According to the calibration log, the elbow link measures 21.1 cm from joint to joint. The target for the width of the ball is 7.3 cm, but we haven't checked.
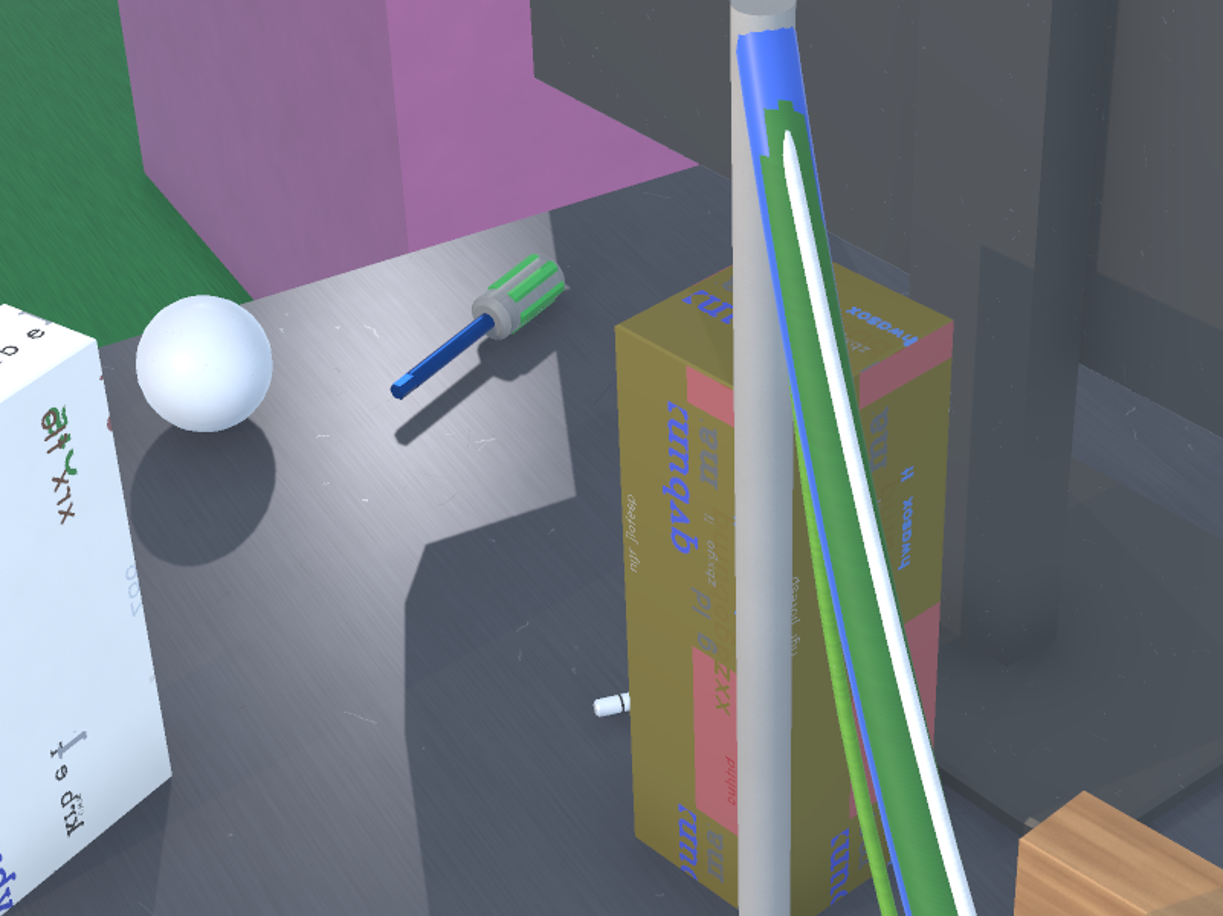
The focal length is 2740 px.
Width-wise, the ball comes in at 5.5 cm.
